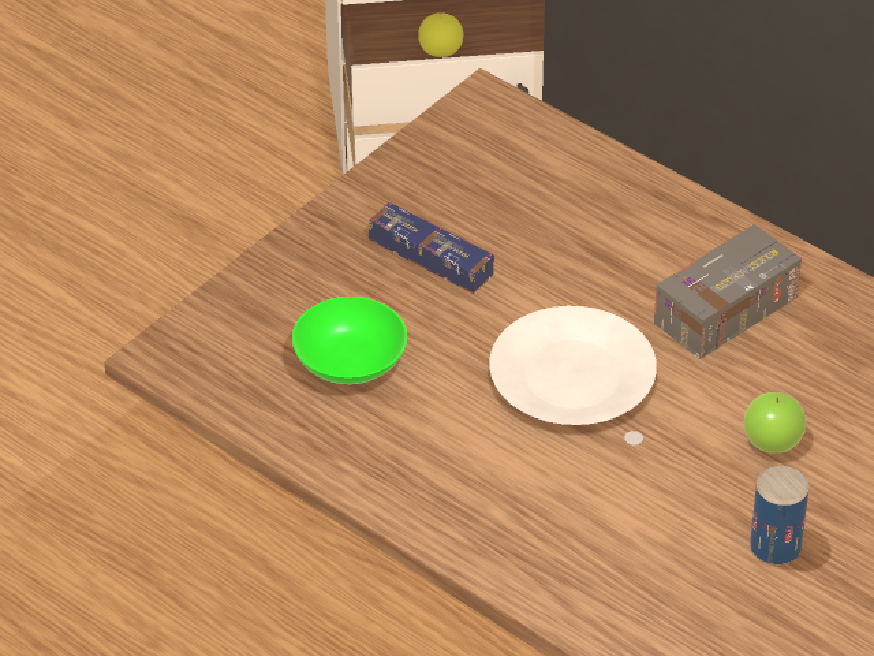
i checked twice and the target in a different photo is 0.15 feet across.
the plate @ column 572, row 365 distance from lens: 14 feet
